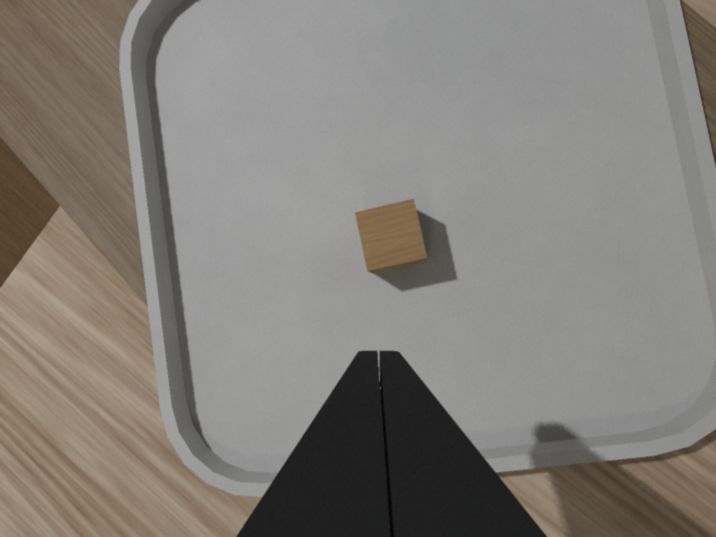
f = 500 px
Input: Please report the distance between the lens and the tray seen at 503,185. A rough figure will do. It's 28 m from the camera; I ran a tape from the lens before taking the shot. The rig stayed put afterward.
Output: It looks closer to 28 cm, so I'd double-check that 28 m.
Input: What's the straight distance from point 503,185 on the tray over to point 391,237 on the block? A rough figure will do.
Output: 8 cm
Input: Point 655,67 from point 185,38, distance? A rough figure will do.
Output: 28 cm
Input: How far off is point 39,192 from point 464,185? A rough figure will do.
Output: 122 cm
